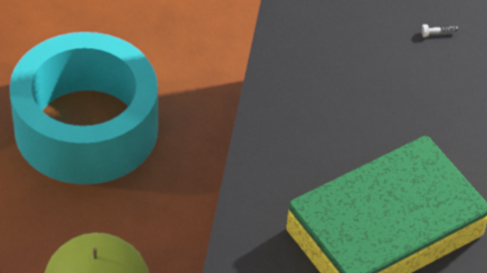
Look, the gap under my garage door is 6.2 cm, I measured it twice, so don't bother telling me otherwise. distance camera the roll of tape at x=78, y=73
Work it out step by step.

True size ~ 10.4 cm
Endpoints: (12, 108), (157, 108)
Size in the image = 157 - 12 = 145 px
Focal length ~ 1580 px
Depth = focal length * true size / size in the image = 1580 * 10.4 / 145 = 113.3 cm
